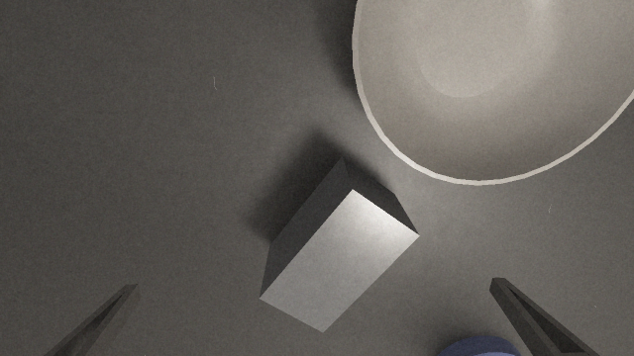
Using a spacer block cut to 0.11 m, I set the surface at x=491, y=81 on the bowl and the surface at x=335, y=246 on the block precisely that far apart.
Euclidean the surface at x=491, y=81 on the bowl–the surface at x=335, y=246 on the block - 0.11 m
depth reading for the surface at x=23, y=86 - 0.15 m
